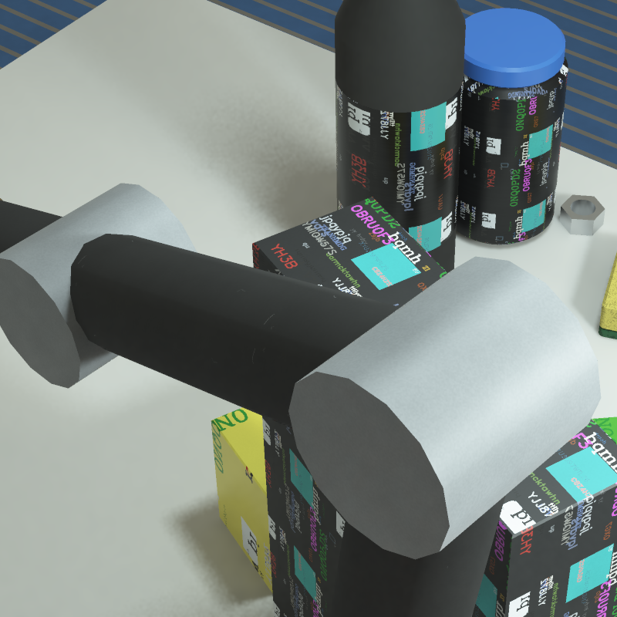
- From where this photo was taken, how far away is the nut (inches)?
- 44.2 inches
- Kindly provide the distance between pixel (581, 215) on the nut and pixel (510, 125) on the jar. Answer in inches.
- 4.2 inches
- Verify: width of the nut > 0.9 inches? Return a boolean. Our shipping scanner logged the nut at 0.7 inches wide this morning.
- False
